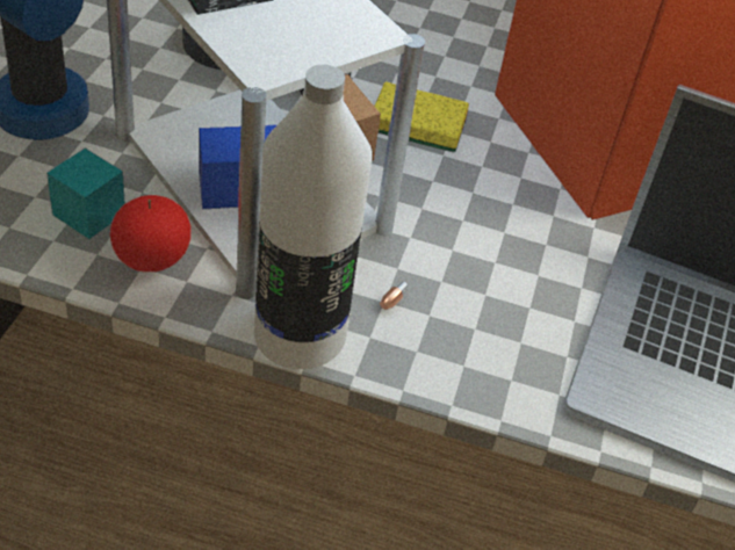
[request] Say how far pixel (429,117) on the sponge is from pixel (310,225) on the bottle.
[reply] From pixel (429,117) on the sponge to pixel (310,225) on the bottle it is 406 mm.
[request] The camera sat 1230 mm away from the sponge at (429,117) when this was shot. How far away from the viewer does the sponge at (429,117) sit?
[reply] In camera coordinates, the sponge at (429,117) has a depth of 1230 mm.
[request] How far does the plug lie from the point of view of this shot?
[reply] Seen from the camera, the plug lies at a depth of 1032 mm.
